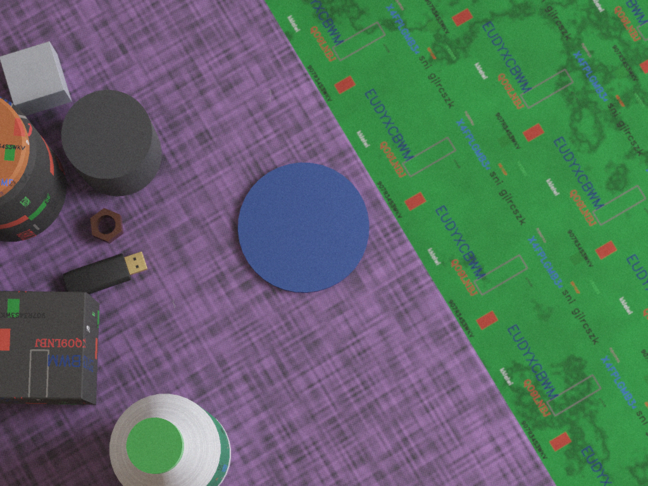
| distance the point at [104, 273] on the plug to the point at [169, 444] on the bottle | 21.7 cm |
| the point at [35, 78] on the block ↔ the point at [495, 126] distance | 97.5 cm |
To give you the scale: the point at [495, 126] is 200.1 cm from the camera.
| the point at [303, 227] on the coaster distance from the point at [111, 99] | 15.1 cm |
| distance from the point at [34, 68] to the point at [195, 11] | 11.6 cm |
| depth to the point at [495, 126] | 200.1 cm |
